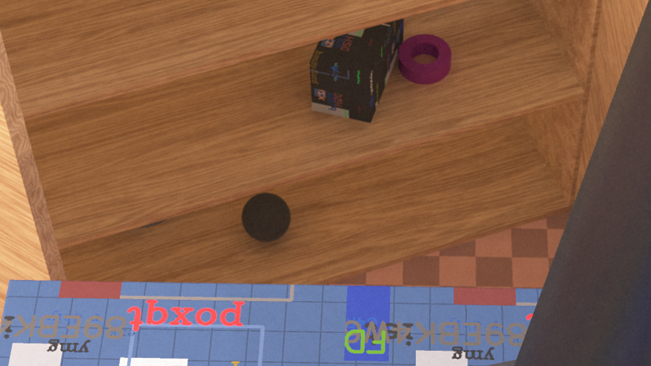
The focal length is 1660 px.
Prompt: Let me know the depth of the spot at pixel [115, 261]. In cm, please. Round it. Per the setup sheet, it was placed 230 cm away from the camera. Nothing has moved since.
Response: 230 cm

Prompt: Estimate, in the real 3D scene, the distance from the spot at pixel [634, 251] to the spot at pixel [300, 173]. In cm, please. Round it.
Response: approximately 149 cm

